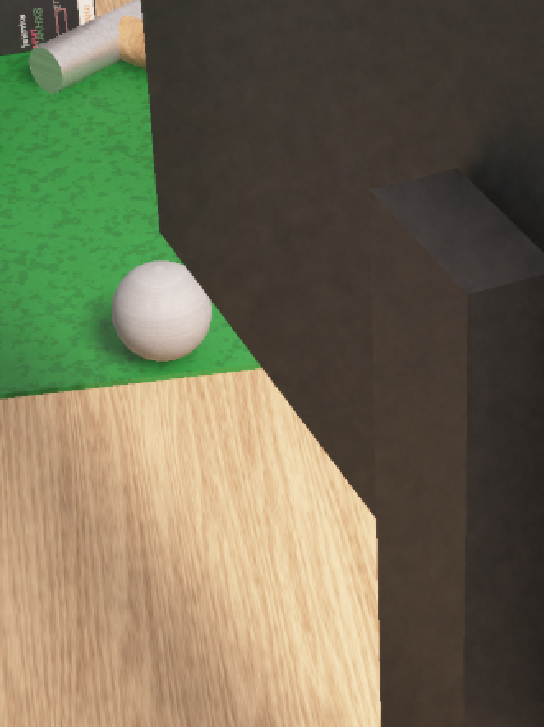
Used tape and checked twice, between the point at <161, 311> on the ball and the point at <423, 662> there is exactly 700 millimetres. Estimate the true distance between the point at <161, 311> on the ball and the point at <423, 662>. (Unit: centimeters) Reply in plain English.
Using the given value, 70 cm.
